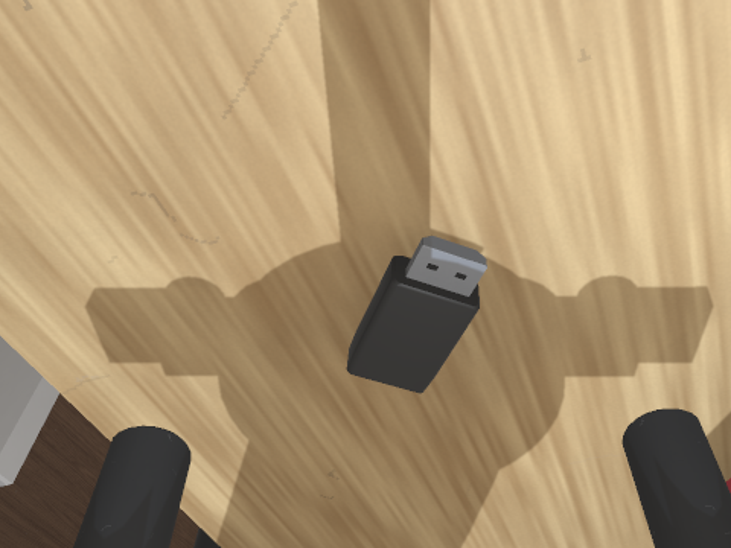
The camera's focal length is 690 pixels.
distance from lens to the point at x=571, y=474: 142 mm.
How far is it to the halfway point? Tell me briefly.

That would be 71 mm.

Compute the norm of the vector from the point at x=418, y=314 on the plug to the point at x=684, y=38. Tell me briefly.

52 mm

